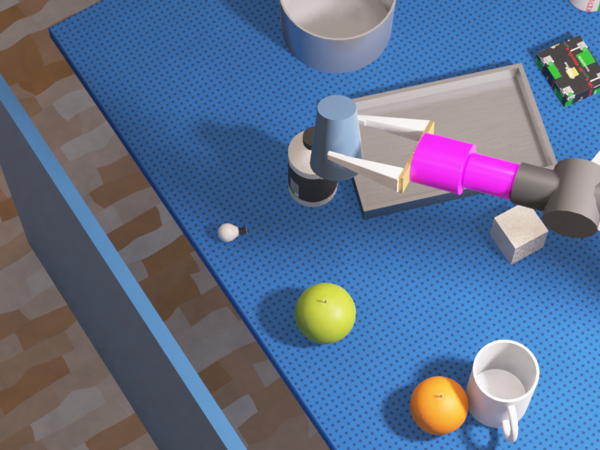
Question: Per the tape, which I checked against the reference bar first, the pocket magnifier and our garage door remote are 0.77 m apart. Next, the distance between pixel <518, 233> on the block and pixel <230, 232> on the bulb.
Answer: approximately 0.4 m

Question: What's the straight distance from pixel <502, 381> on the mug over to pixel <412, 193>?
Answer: approximately 0.3 m

